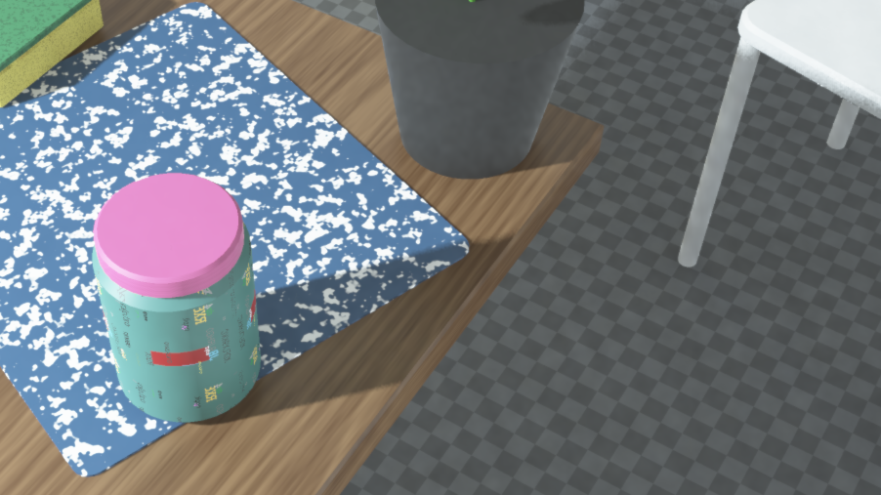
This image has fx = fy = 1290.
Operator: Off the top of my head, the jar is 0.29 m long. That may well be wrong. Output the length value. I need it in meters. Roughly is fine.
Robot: The span of the jar along its longest direction is 0.14 m.
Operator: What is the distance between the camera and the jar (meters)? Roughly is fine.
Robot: Seen from the camera, the jar lies at a depth of 0.64 m.
